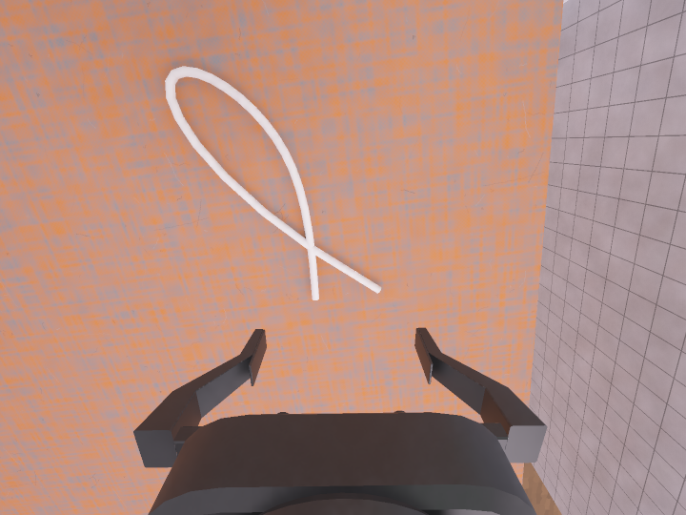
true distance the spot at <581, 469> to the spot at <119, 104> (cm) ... 107.4
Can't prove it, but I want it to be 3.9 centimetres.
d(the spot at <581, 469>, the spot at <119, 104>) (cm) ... 107.4
